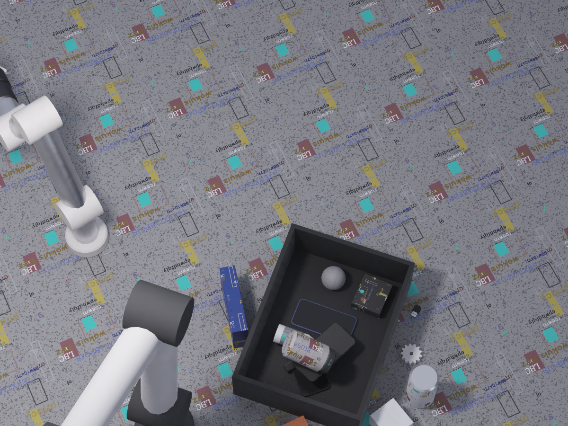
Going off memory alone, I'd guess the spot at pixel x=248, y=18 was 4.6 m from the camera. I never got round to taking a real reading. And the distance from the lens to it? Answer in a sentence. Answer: I'd say 4.02 m.
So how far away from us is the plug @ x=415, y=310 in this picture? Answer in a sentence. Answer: I'd say 3.66 m.
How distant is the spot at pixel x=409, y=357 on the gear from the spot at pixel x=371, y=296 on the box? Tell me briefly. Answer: Straight line: 0.17 m.
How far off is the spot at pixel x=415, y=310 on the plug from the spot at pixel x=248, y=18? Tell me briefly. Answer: Approximately 0.9 m.
